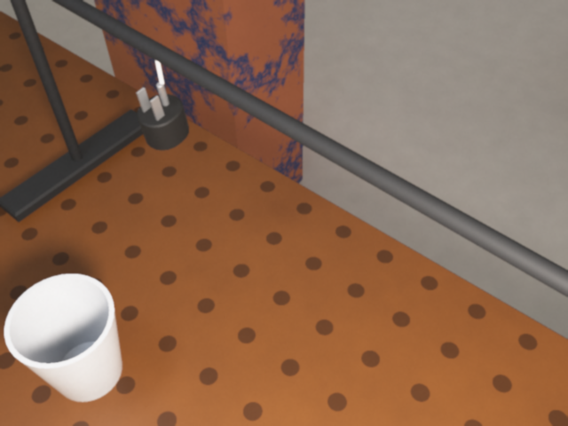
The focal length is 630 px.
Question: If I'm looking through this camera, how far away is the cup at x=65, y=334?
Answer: 0.468 m

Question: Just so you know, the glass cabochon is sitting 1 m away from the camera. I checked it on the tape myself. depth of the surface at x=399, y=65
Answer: 2.191 m

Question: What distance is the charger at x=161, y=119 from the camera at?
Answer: 0.407 m

